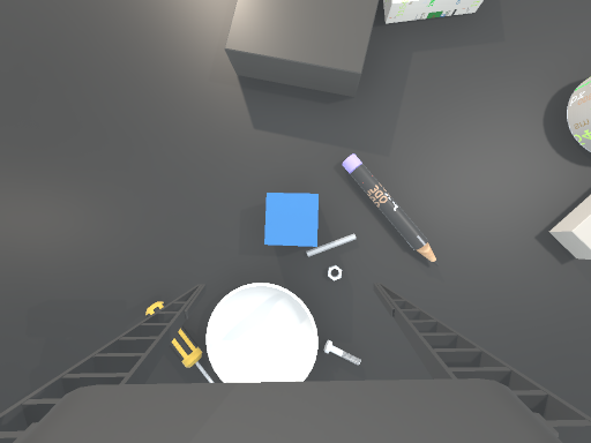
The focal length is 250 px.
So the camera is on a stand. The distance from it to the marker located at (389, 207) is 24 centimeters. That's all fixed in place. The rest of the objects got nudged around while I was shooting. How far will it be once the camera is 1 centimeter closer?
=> That comes to 23 centimeters.
